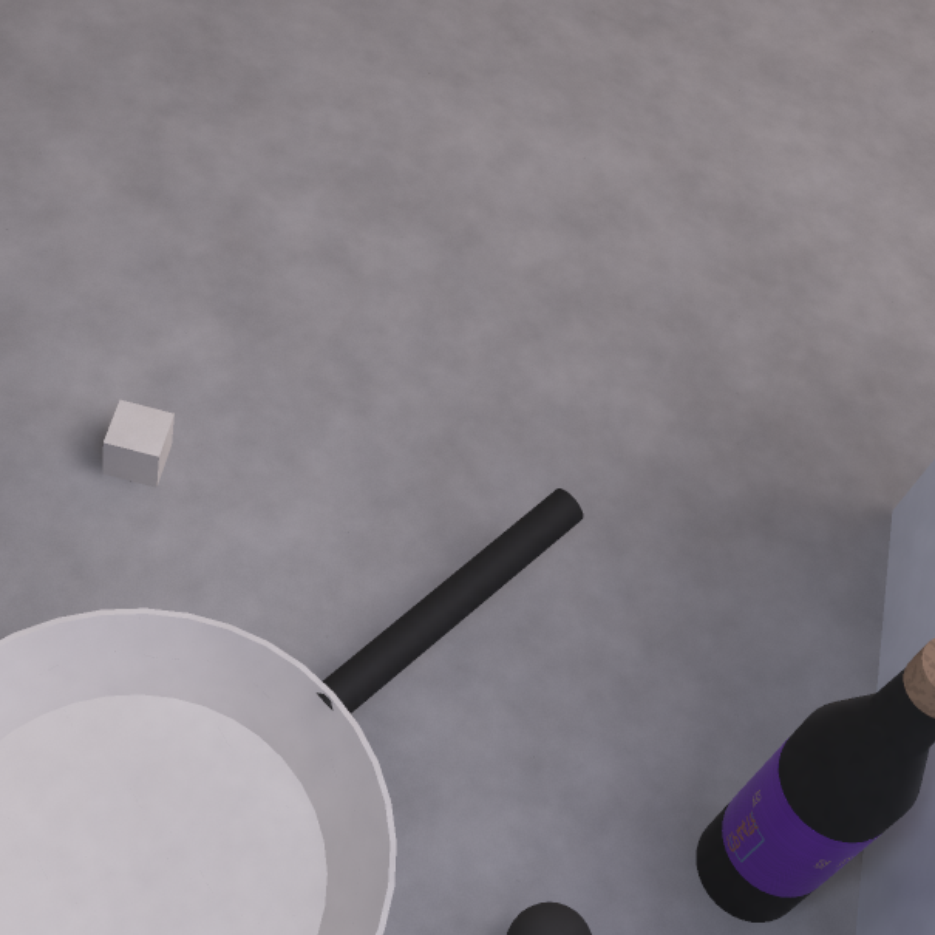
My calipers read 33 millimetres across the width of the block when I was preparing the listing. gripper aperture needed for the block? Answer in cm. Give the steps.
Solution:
Actual span ≈ 3.3 cm, as given
No estimate is needed, so the answer is 3.3 cm.
